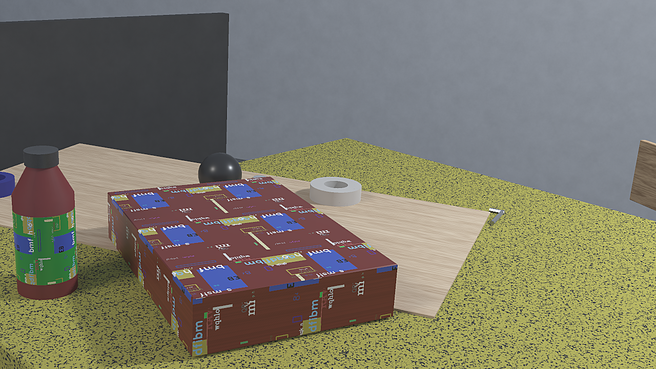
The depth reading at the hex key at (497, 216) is 101.7 cm.
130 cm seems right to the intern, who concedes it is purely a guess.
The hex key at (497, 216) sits 101.7 cm from the camera.
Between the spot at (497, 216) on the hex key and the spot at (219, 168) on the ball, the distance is 36 cm.
